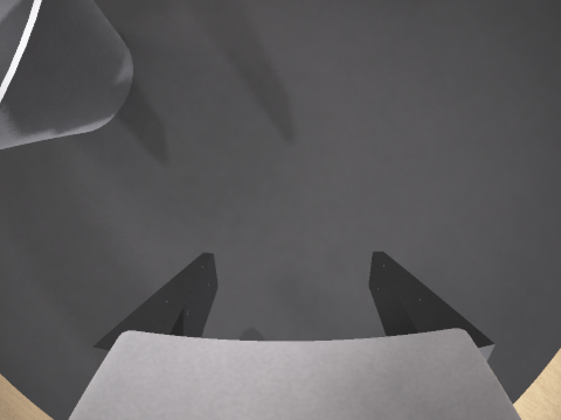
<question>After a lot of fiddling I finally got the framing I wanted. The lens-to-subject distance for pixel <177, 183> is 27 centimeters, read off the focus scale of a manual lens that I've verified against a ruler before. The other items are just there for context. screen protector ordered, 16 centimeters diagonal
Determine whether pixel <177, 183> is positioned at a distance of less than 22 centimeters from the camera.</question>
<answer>no</answer>
